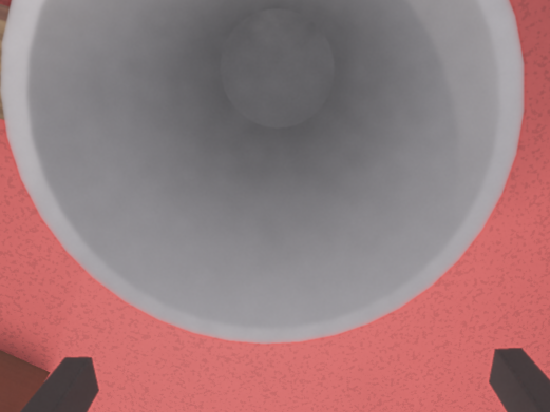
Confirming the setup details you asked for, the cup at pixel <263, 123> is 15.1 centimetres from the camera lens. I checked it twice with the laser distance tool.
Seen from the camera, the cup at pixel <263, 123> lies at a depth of 15.1 centimetres.
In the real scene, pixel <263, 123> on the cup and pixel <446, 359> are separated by 15.1 centimetres, point to point.
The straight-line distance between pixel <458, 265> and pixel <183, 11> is 15.4 centimetres.
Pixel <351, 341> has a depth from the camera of 19.8 centimetres.
